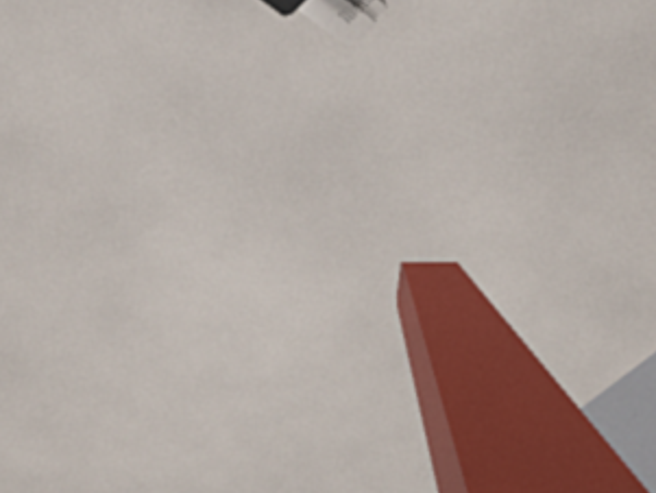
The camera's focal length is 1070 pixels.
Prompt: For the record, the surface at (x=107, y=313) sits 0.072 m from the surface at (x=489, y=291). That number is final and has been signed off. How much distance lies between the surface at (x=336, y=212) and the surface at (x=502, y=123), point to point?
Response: 0.032 m

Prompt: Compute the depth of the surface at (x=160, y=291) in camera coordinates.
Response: 0.2 m

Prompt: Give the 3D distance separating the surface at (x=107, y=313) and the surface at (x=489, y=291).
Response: 0.072 m

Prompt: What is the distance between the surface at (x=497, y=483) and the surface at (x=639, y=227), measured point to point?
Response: 0.152 m

